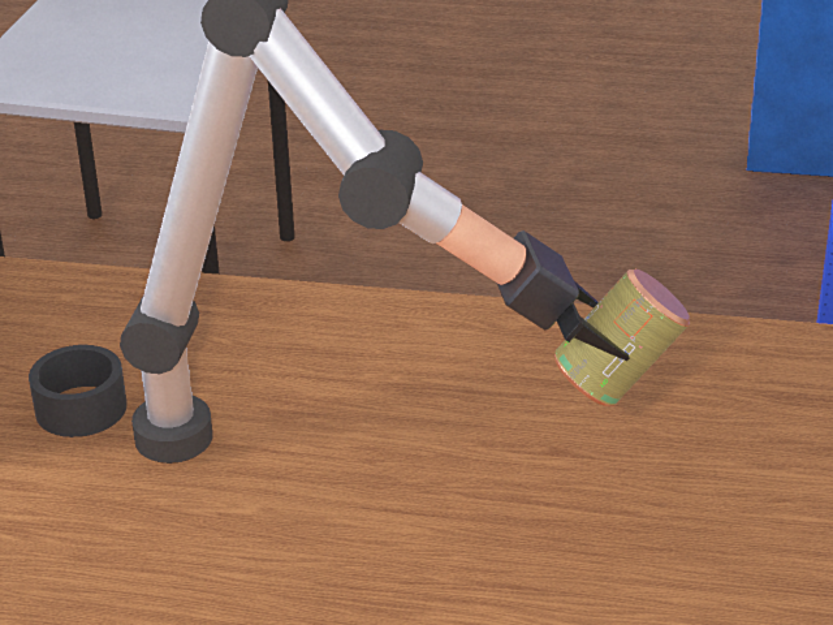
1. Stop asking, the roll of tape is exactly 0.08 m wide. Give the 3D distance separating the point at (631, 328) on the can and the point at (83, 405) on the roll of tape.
0.5 m
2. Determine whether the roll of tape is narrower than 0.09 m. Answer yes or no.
yes
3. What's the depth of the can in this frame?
1.37 m
